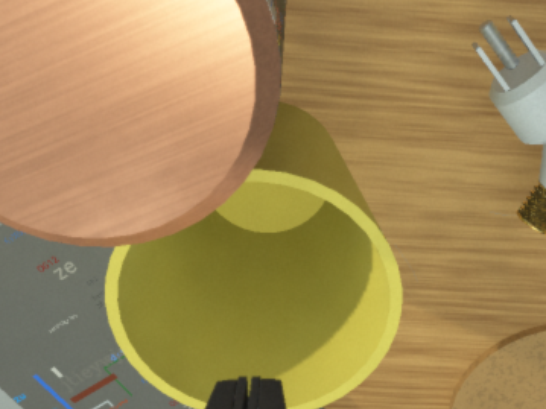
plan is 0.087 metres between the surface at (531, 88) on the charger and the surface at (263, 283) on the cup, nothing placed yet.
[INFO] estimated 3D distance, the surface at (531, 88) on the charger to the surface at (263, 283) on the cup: 0.104 metres
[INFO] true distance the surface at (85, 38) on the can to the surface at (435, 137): 0.159 metres
